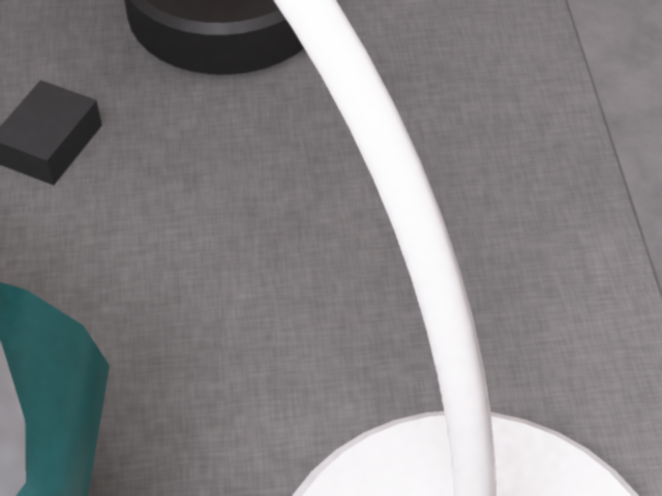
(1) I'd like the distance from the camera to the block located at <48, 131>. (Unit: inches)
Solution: 24.5
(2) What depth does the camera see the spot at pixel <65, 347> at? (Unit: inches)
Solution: 14.9
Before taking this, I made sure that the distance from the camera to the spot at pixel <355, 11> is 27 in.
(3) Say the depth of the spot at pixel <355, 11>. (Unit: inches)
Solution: 27
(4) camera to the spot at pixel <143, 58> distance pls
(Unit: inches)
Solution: 26.2
